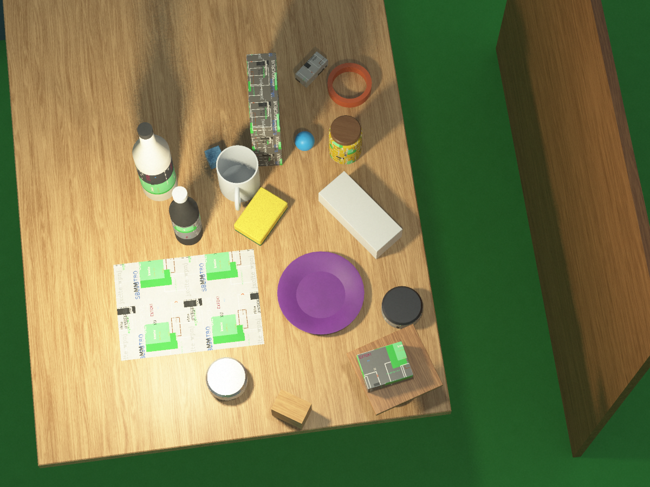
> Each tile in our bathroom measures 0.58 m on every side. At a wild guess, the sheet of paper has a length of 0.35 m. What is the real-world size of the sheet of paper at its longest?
It comes to about 0.29 m.
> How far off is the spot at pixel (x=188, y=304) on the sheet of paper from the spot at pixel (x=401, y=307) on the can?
Around 0.45 m.
